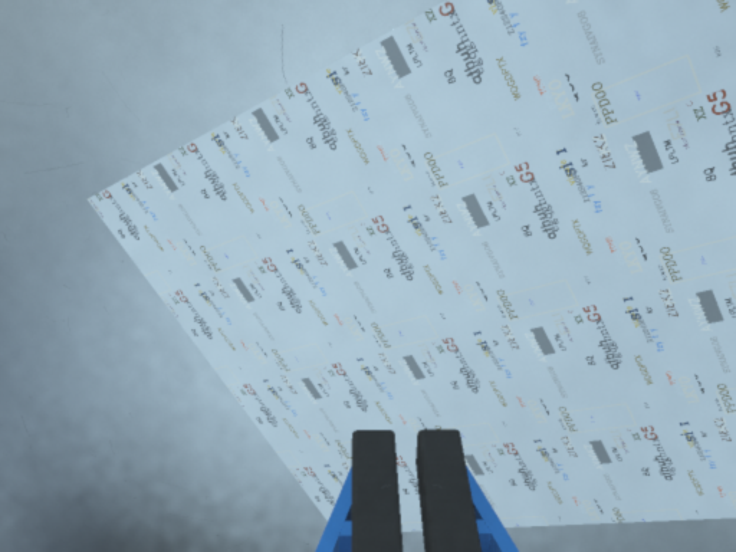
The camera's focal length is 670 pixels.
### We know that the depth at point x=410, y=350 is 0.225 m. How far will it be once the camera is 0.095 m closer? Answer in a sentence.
It works out to 0.13 m.

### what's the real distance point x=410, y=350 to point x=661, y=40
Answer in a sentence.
It comes to 0.12 m.

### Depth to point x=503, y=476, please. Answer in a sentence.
The depth is 0.242 m.

